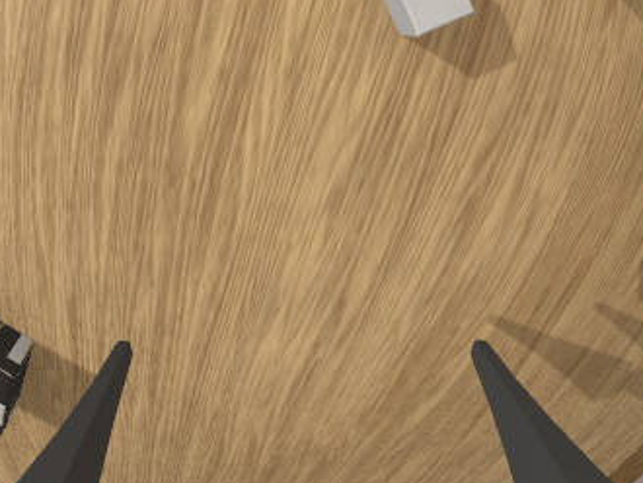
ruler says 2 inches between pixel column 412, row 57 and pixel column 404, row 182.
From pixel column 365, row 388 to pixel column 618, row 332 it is 7.4 inches.
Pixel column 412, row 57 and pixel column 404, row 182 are 2 inches apart.
